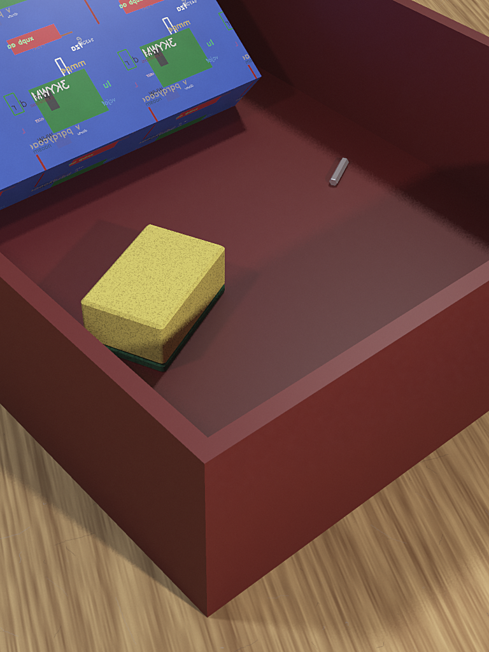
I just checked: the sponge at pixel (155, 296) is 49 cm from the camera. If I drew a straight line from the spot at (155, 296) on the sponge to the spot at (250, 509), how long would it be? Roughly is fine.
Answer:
approx. 14 cm
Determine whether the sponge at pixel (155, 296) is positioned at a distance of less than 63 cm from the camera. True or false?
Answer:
true
